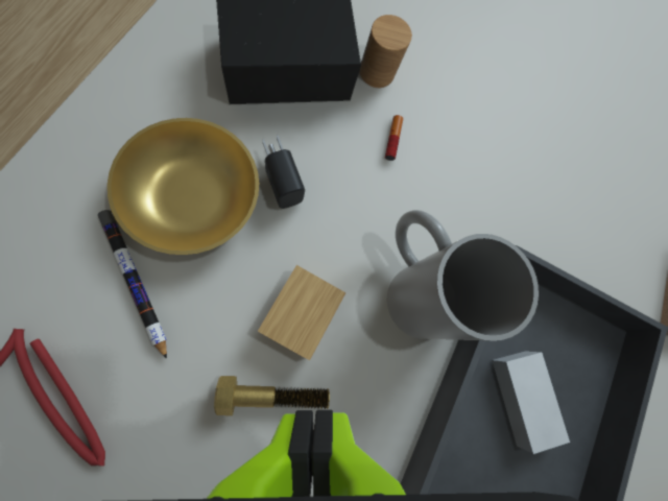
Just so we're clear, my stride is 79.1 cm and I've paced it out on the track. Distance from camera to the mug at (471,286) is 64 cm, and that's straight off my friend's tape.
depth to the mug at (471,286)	64 cm
